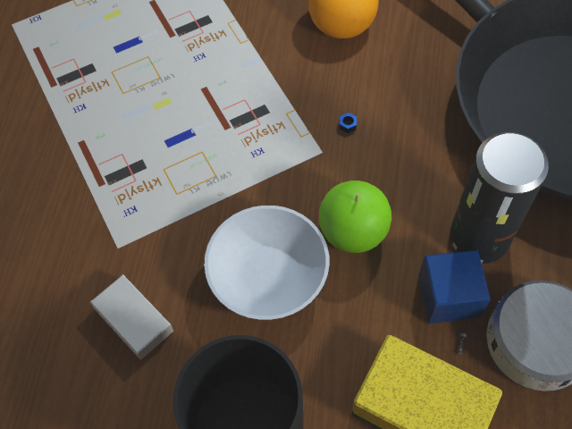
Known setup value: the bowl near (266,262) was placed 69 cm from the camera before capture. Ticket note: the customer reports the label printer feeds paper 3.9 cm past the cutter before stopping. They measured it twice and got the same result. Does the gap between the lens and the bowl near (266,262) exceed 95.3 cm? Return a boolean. false
